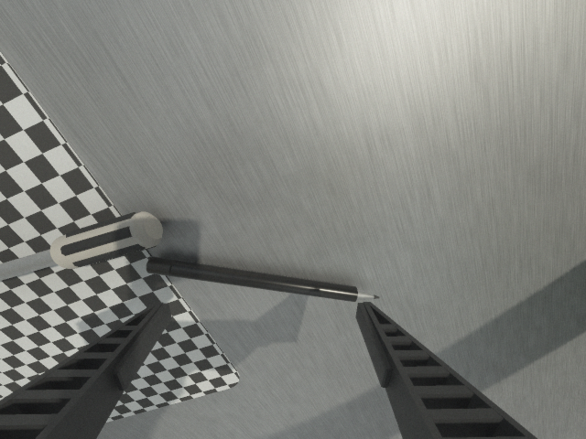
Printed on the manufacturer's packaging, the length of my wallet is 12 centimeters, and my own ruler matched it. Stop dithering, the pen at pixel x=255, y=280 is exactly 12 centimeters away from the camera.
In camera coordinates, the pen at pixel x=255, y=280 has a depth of 12 centimeters.
